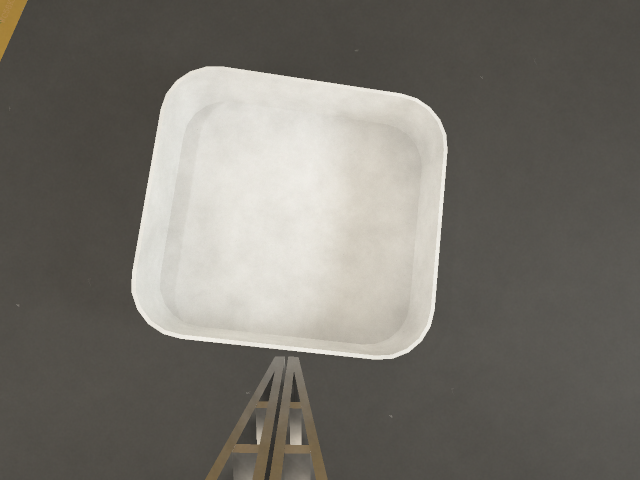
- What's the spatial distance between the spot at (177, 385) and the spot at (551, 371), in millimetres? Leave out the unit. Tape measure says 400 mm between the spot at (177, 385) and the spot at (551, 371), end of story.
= 400
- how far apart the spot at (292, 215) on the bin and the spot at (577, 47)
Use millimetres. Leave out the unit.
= 405
